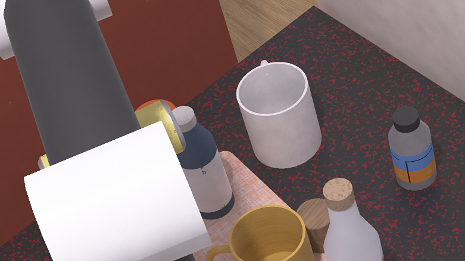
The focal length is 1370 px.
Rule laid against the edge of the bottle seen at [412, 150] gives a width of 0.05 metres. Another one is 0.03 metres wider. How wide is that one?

0.08 metres

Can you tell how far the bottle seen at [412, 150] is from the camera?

around 1.68 metres

